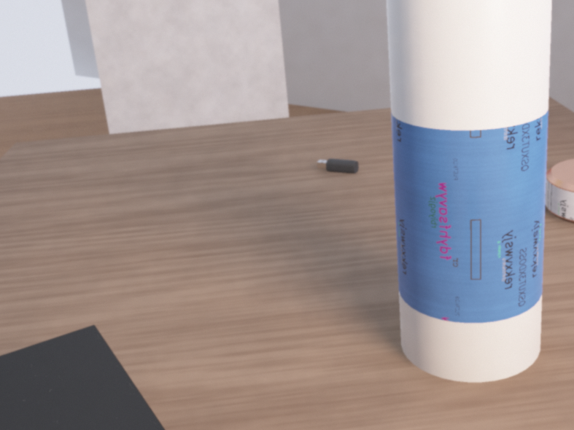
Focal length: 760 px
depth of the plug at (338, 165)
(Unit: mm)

About 792 mm

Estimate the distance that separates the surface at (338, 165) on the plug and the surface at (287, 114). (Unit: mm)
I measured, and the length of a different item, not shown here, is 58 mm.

About 1317 mm

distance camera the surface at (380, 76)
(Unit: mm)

About 3867 mm

